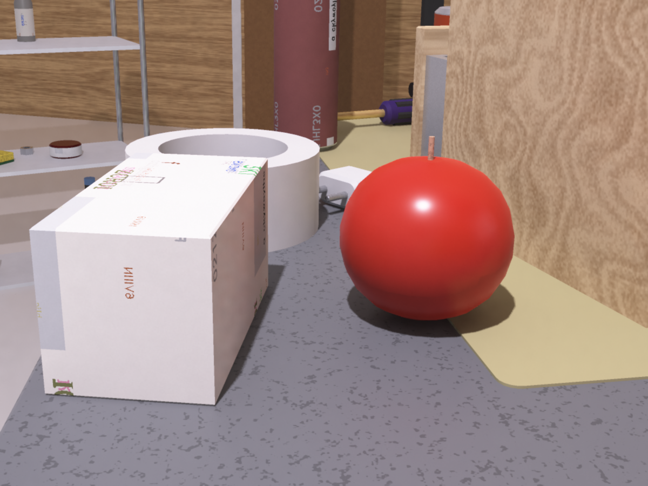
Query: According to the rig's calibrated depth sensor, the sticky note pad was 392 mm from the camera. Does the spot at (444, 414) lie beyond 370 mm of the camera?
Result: No
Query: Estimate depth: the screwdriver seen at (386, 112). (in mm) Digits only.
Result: 814
